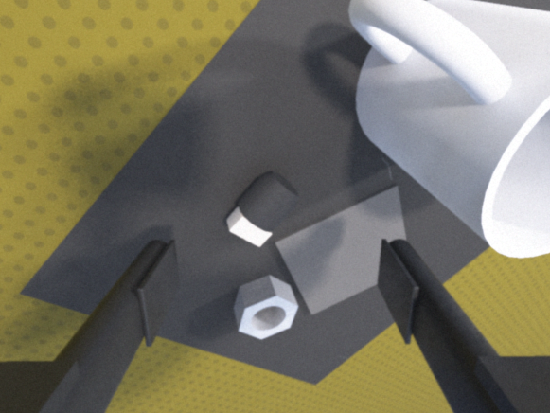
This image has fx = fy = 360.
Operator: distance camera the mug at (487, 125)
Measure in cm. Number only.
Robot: 9.6
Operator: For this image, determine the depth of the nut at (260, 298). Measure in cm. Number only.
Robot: 20
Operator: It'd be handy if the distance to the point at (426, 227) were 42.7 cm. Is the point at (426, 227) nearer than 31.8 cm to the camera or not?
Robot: yes
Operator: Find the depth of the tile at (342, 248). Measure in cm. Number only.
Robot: 21.2
